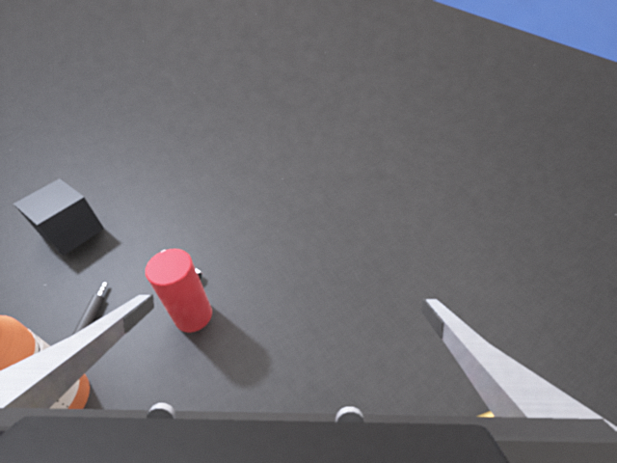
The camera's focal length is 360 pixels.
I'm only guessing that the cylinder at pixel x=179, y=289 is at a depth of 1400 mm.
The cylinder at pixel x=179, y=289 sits 239 mm from the camera.
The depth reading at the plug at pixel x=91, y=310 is 285 mm.
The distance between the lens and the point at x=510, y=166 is 412 mm.
